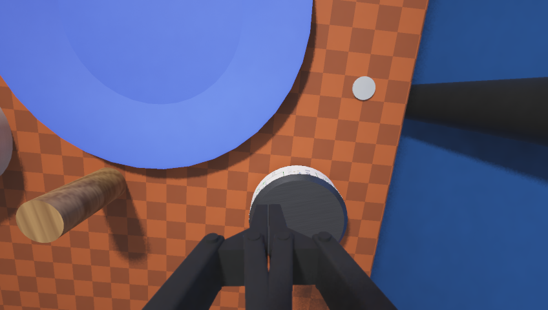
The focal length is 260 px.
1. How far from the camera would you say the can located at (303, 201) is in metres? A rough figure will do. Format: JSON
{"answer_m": 0.22}
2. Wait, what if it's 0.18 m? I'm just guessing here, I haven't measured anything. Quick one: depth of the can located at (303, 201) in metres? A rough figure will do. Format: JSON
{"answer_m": 0.22}
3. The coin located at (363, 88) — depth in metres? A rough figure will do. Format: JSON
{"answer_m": 0.23}
